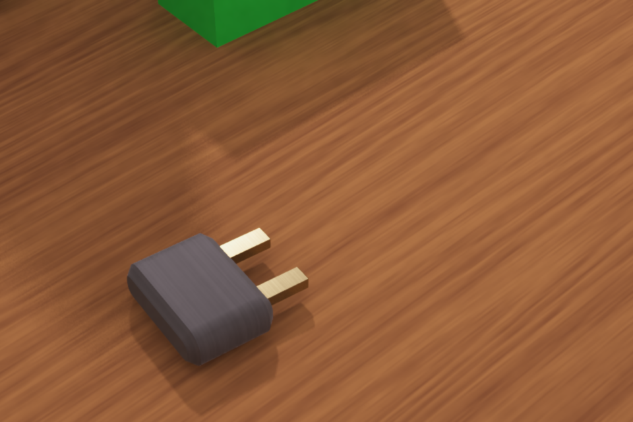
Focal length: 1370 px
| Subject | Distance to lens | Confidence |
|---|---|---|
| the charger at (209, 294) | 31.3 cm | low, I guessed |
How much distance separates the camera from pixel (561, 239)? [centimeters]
45.3

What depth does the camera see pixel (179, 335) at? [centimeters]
40.7

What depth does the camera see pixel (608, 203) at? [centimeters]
46.5

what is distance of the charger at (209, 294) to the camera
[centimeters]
41.6

